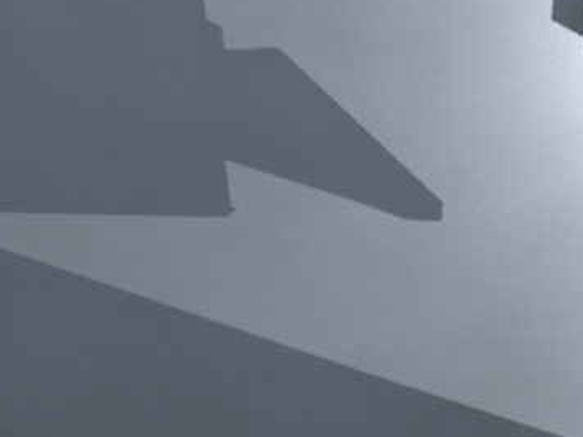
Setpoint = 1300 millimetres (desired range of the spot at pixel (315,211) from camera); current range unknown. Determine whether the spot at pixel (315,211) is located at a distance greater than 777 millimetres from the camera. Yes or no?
no
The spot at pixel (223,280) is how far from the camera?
Around 162 millimetres.
